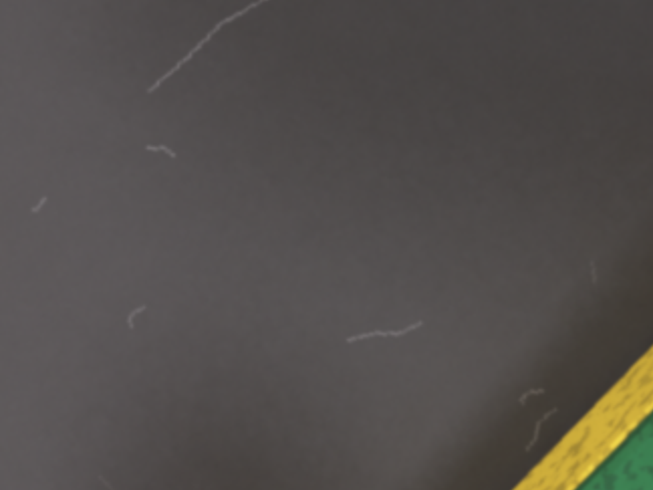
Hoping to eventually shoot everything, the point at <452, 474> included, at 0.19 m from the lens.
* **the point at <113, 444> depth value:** 0.23 m
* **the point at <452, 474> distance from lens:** 0.22 m
